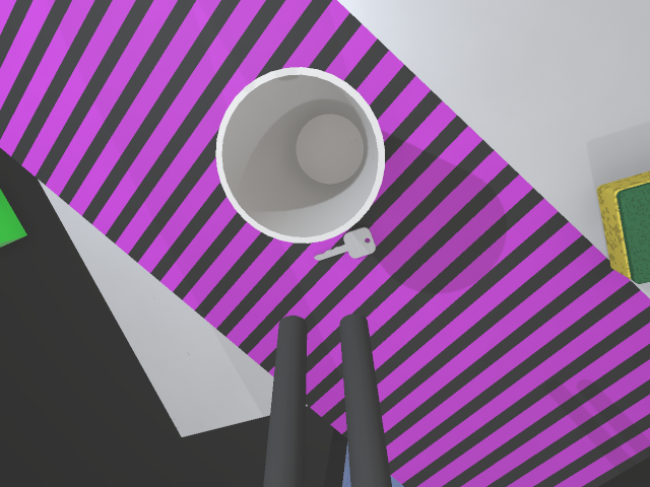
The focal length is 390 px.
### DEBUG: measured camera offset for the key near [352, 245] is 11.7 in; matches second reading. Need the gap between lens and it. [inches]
11.7 in

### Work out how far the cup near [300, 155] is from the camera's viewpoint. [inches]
11.1 in

